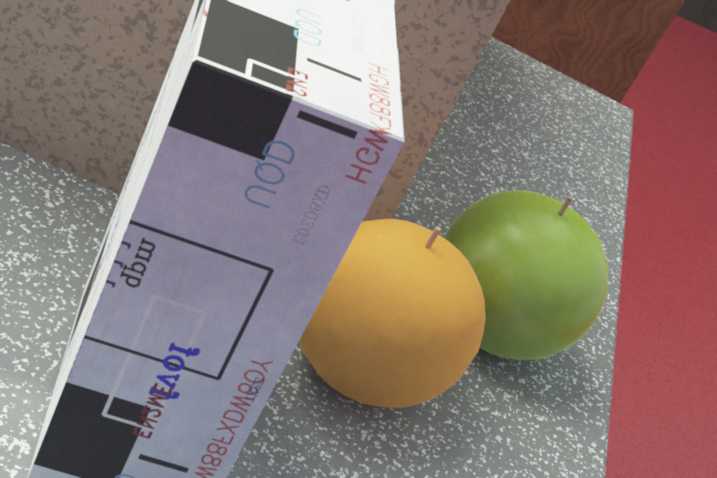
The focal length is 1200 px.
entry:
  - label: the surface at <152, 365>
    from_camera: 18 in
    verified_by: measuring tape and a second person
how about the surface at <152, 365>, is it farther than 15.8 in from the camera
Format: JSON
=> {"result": true}
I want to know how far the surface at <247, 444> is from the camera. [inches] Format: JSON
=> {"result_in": 22.3}
